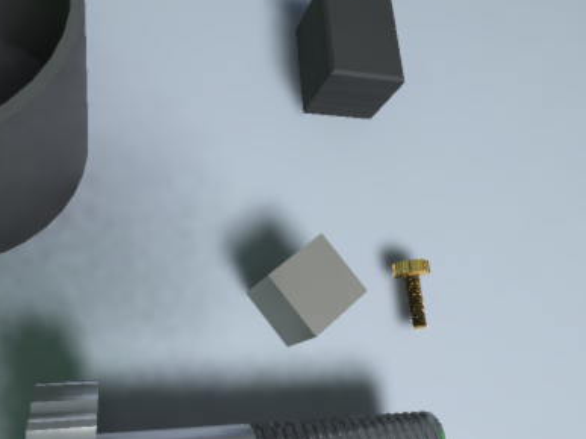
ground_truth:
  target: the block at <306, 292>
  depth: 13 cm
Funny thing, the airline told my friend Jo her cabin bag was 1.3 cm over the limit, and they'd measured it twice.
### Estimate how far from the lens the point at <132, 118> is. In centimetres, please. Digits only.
15.3

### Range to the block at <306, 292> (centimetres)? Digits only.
13

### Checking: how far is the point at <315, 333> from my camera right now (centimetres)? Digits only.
12.8

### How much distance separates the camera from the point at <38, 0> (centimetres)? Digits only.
12.2

